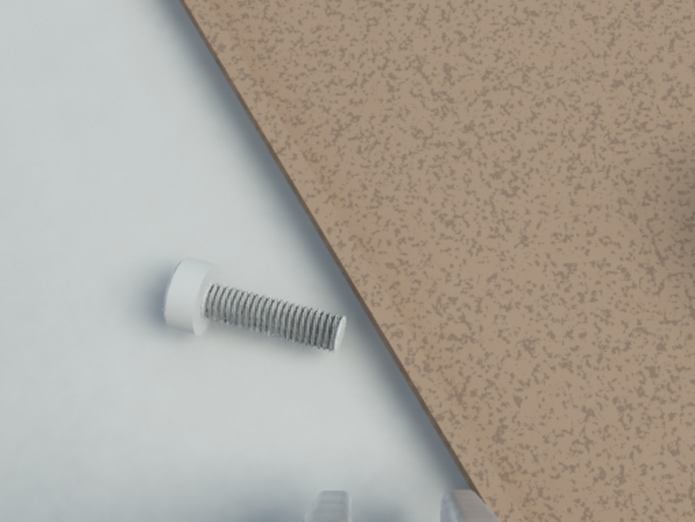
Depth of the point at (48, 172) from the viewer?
roughly 17.9 centimeters
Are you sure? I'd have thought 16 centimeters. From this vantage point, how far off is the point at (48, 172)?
roughly 17.9 centimeters
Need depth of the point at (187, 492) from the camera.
roughly 15.6 centimeters
